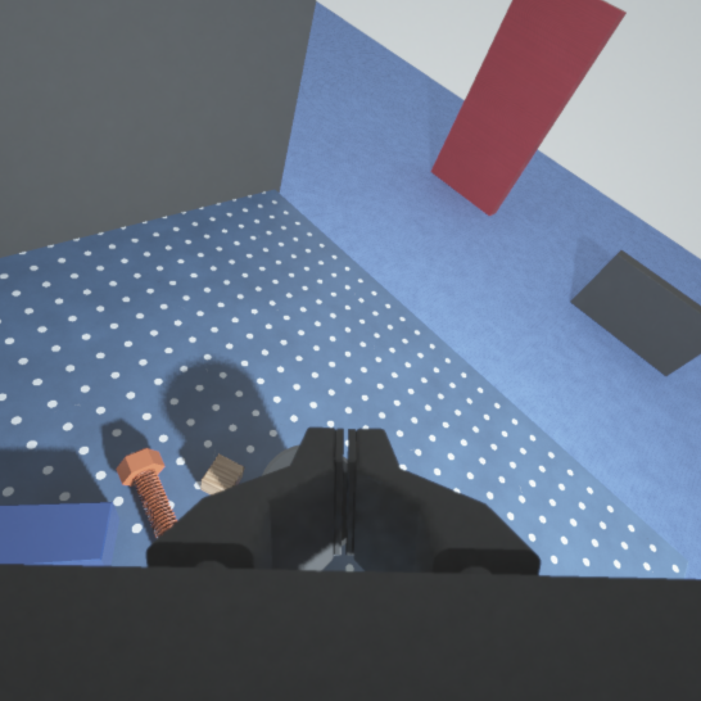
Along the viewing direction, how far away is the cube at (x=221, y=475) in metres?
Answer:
0.378
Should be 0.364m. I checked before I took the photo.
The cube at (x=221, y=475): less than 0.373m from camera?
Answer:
yes
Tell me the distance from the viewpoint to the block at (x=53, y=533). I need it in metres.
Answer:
0.288
